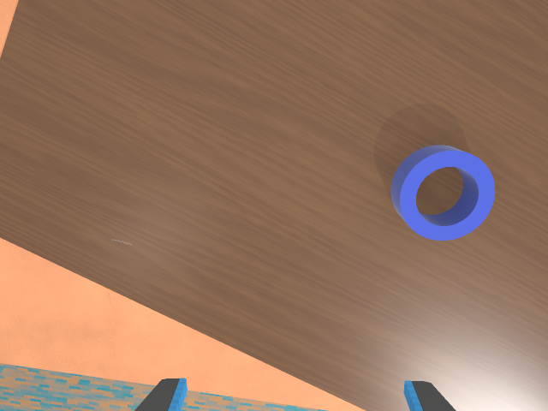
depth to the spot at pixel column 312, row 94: 216 mm
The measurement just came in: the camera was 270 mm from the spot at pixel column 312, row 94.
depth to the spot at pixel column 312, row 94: 270 mm
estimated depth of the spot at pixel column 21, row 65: 270 mm
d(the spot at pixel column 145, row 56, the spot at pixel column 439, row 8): 189 mm
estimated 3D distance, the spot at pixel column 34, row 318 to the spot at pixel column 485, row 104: 372 mm
